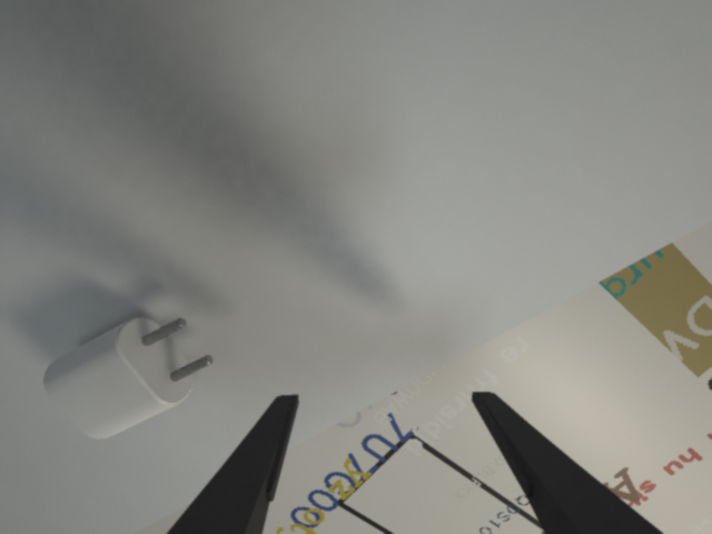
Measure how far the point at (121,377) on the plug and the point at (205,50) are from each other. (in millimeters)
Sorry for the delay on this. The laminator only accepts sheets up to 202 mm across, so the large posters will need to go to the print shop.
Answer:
124 mm
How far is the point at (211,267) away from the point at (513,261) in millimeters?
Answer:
129 mm
